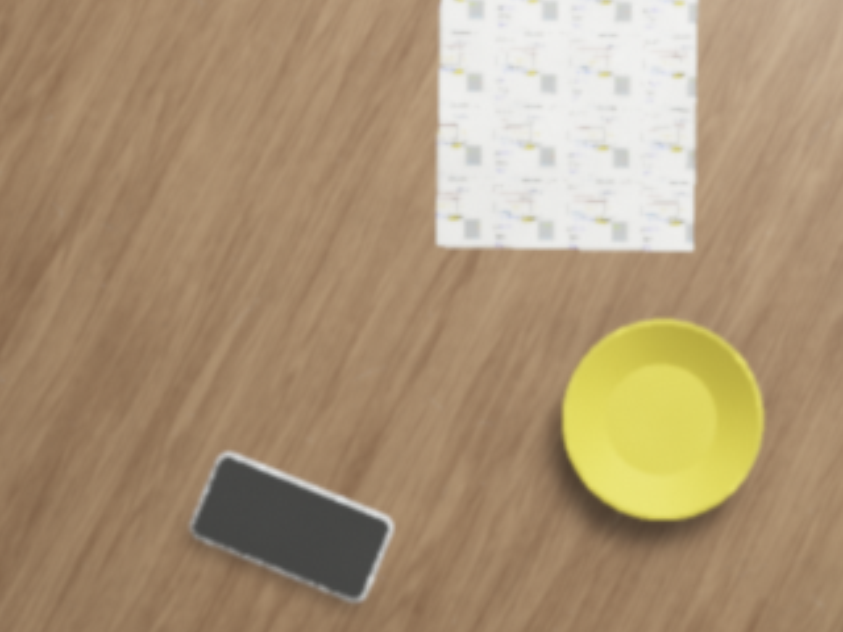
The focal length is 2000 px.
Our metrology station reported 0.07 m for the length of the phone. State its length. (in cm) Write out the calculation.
Actual size = 7.0 cm (from the question)
No estimate is needed, so the answer is 7.0 cm.
